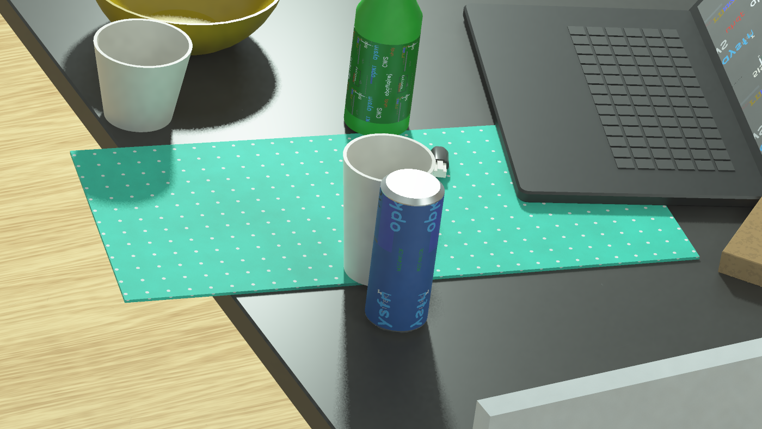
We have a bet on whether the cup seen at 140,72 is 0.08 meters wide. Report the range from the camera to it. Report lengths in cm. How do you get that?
True size ≈ 7.7 cm
Endpoints: (98, 75), (184, 75)
Size in pixels = 184 - 98 = 86 px
Focal length ≈ 2920 px
Distance = focal length · true size / size in pixels = 2920 · 7.7 / 86 = 261.4 cm
